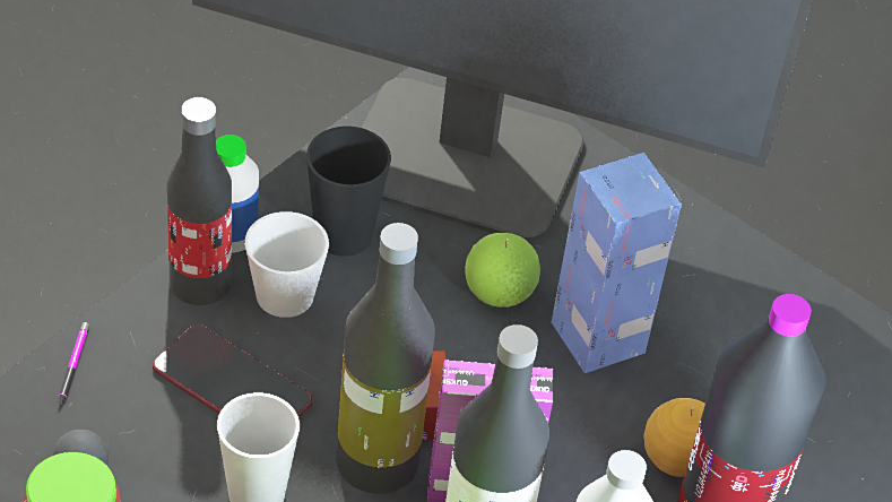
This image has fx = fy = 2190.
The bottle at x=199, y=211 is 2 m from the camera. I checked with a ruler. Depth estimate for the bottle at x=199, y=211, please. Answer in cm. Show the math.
Distance from the camera = 200.0 cm (your figure)
There's nothing to calculate: the depth is 200.0 cm.
